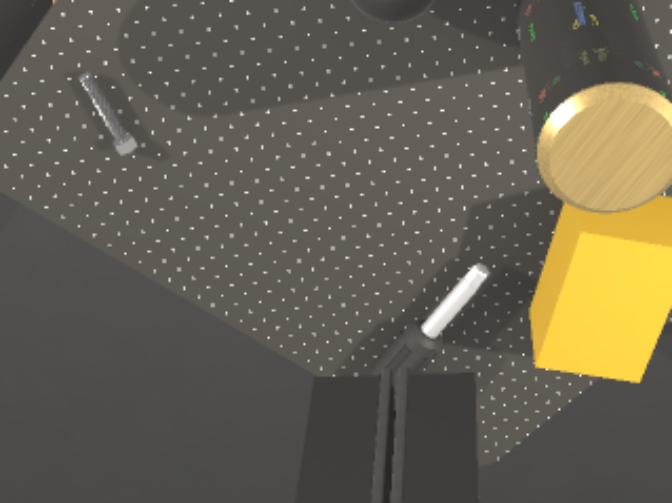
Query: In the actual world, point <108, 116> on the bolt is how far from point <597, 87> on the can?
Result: 10 inches.
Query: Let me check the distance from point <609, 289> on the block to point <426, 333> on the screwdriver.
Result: 4 inches.
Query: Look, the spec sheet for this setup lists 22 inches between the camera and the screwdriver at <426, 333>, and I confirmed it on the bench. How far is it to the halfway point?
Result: 11 inches.
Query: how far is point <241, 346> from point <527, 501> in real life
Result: 20 inches.
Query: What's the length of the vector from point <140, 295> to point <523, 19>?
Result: 43 inches.
